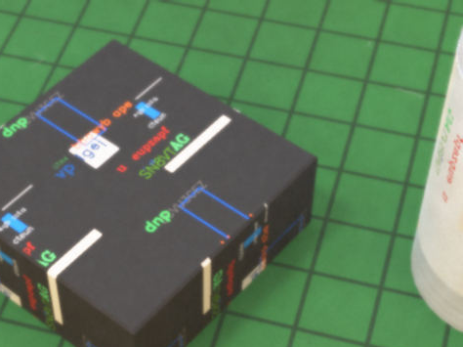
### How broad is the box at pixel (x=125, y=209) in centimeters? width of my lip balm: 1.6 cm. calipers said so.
8.1

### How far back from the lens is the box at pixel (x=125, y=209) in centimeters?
31.8

